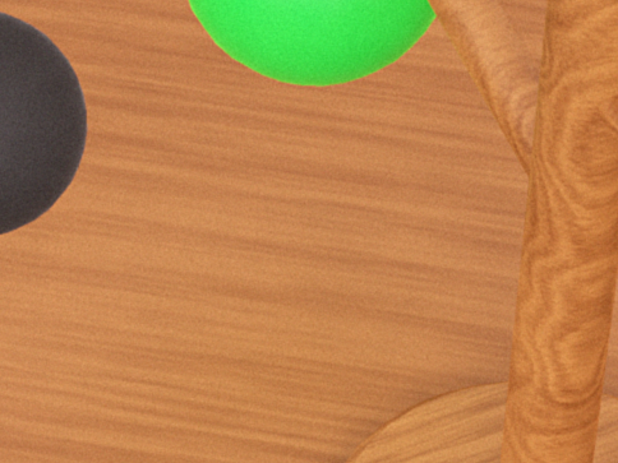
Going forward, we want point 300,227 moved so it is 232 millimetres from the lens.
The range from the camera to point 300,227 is 924 millimetres.
